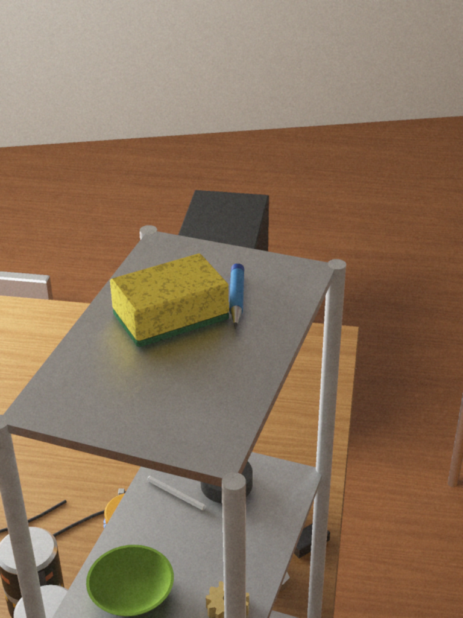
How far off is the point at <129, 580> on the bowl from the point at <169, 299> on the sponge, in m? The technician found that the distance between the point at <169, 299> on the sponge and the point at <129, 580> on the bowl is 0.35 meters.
0.35 meters
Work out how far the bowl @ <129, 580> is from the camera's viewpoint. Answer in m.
1.094 meters
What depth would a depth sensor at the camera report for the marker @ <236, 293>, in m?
0.989 meters
